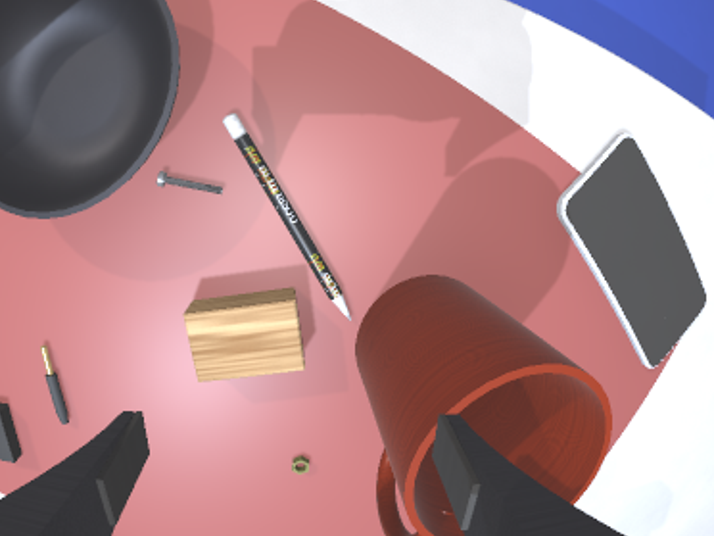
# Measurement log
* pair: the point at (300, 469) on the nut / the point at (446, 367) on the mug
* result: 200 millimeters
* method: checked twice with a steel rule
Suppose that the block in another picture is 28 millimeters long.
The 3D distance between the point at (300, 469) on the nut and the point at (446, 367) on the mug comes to 200 millimeters.
